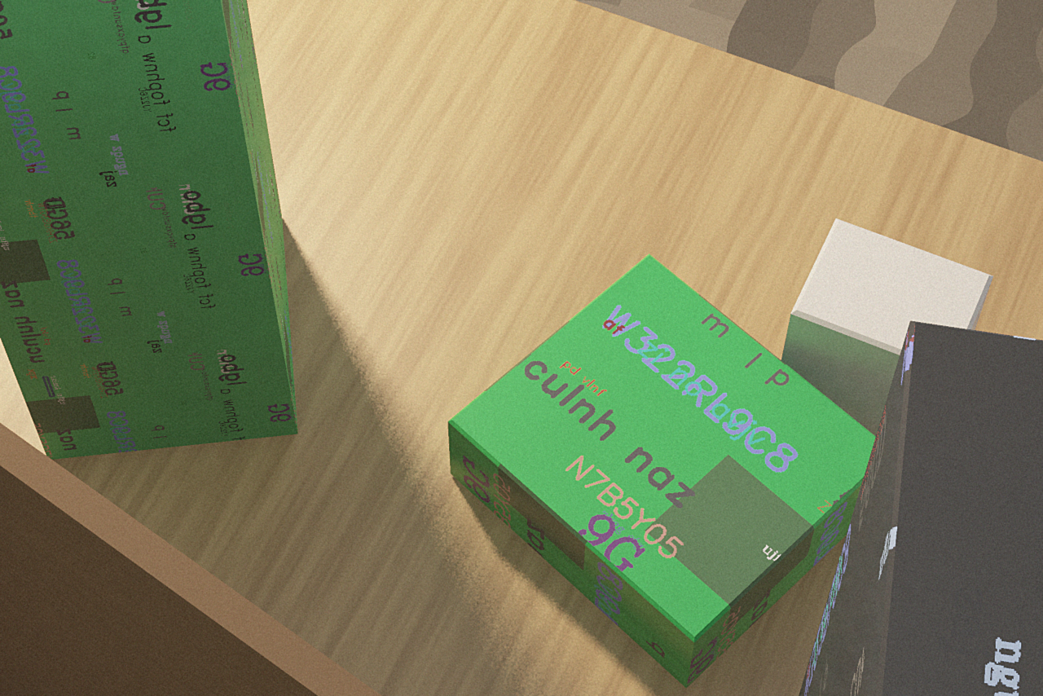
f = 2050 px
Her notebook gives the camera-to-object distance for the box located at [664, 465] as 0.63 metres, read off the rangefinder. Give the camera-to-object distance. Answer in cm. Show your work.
Depth = 63.0 cm, as given
Answer: 63.0 cm
